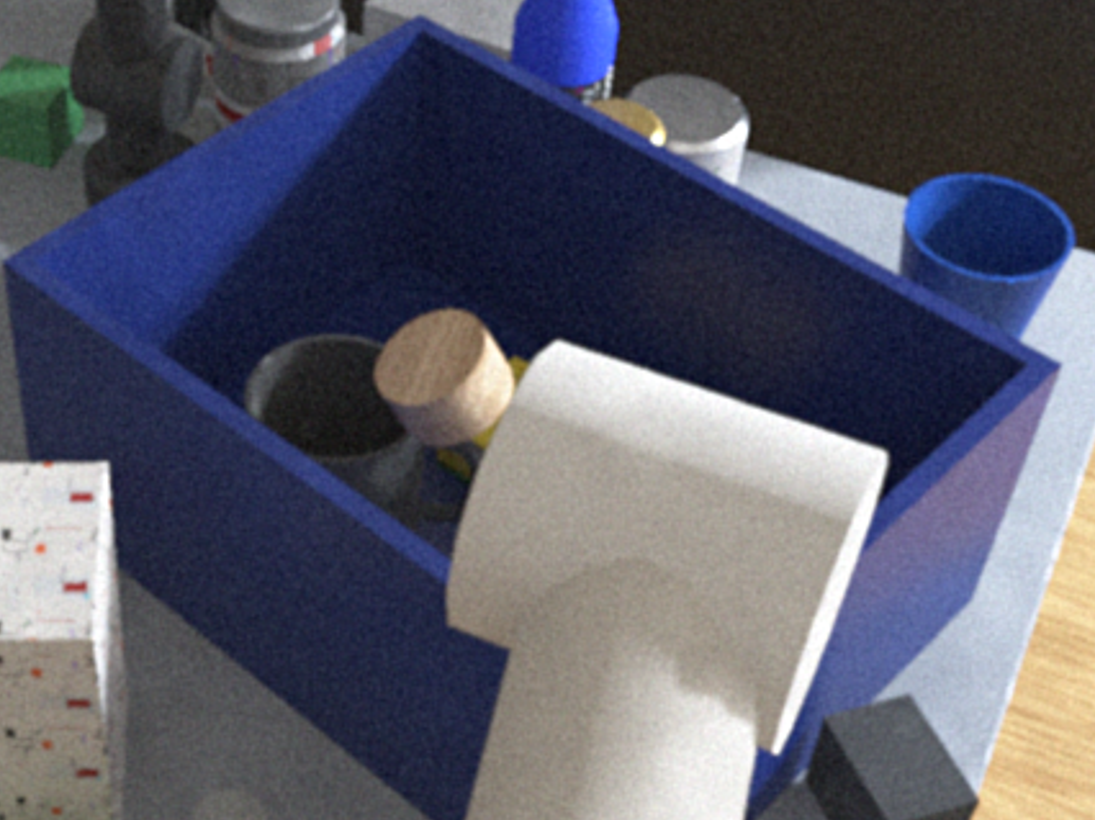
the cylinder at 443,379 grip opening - 5.6 centimetres
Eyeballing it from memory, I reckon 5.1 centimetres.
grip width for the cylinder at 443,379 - 5.6 centimetres
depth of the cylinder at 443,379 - 95.1 centimetres
